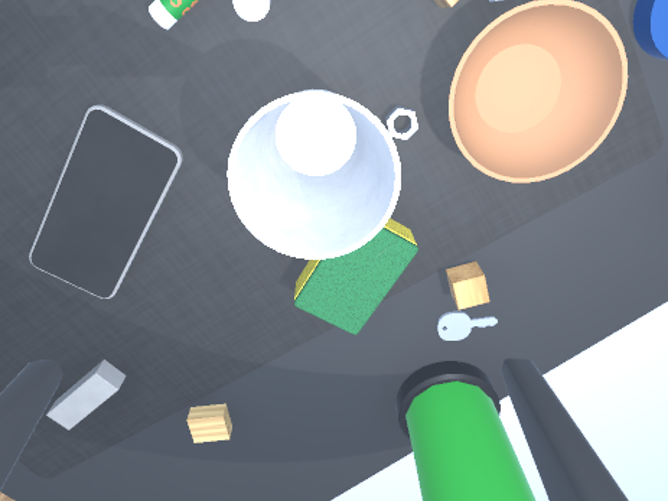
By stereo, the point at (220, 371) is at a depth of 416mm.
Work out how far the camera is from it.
416mm.
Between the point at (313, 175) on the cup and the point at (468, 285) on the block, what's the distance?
About 134mm.
